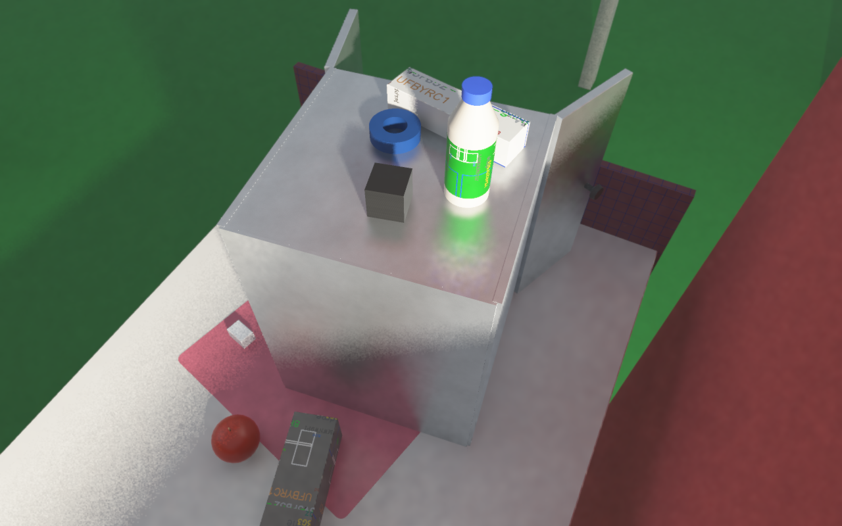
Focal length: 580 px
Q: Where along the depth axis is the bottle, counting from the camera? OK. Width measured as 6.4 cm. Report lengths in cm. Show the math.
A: Real span ~ 6.4 cm (your figure)
Endpoints: (446, 138), (495, 145)
Span in the image = sqrt((495 - 446)**2 + (145 - 138)**2) = 49 px
Distance from the camera = focal length * real span / span in the image = 580 * 6.4 / 49 = 75.8 cm
